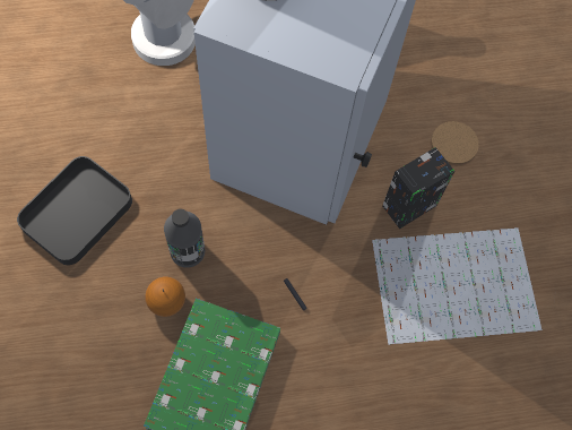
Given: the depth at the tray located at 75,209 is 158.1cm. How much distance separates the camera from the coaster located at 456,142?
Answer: 167.1cm
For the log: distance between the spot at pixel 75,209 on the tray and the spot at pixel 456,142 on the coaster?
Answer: 79cm
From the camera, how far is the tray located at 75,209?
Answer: 158.1cm
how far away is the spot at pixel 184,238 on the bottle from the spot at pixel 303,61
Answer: 43.2cm
